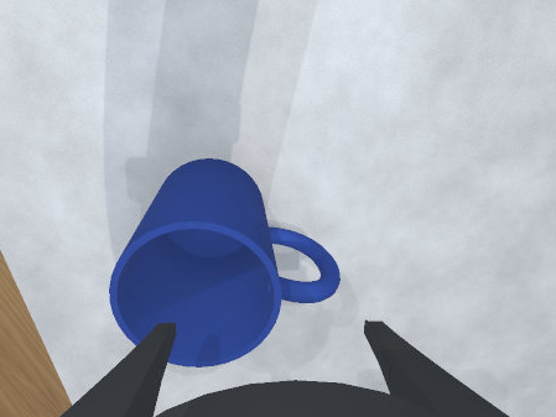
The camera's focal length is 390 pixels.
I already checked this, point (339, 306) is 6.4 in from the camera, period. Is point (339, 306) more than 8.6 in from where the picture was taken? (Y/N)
N
